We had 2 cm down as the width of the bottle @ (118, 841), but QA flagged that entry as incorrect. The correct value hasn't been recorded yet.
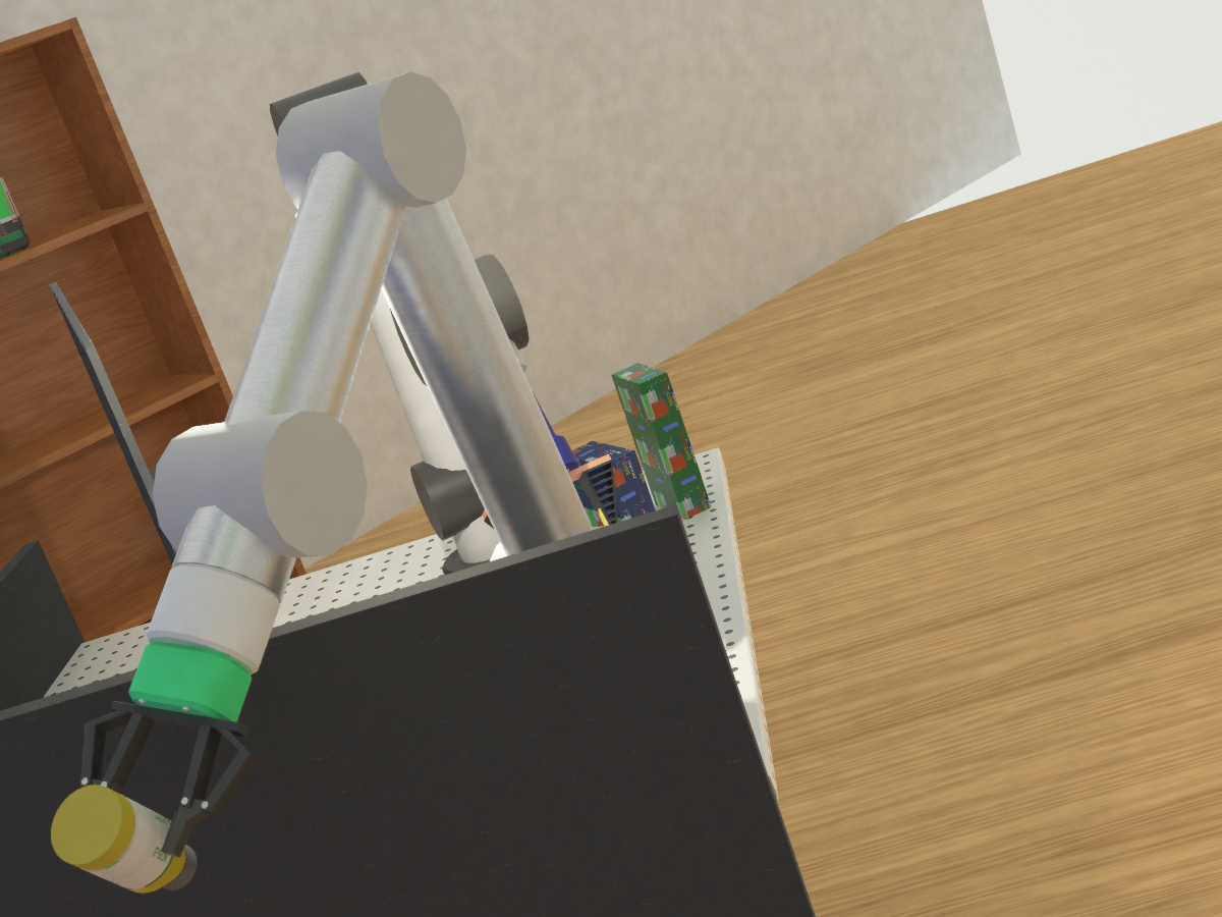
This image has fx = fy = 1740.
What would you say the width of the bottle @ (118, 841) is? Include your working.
Depth ≈ 105.1 cm
Opposite edges: (107, 879), (144, 806)
Size in the image = √((144 - 107)² + (879 - 806)²) = 82 px
Physical size = depth · size in the image / focal length = 105.1 · 82 / 1740 = 5.0 cm
